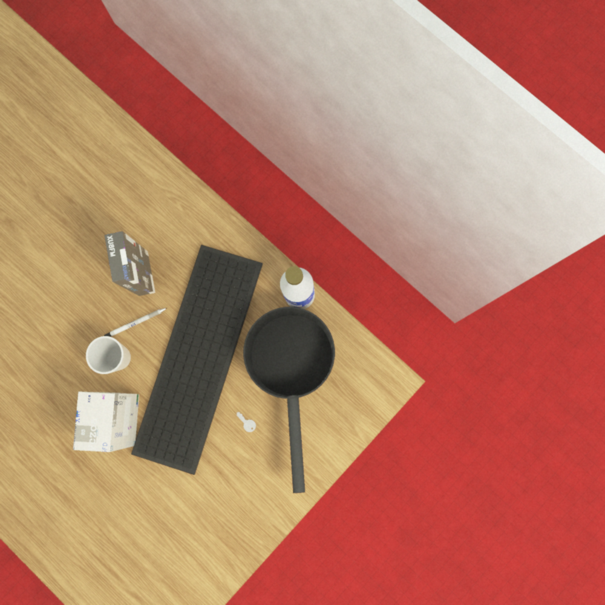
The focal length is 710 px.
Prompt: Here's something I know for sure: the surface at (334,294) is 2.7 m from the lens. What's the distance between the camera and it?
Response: 2.7 m.

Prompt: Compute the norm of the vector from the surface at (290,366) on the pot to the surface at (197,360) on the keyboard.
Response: Around 0.23 m.

